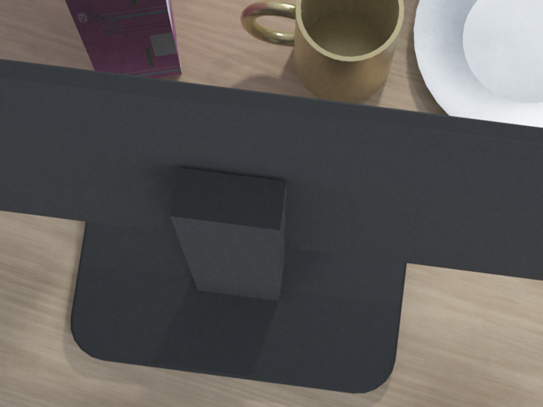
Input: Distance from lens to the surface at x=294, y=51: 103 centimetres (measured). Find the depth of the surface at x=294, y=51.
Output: It's 103 centimetres.
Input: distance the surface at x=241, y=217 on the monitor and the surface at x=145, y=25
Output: I get 23 centimetres.
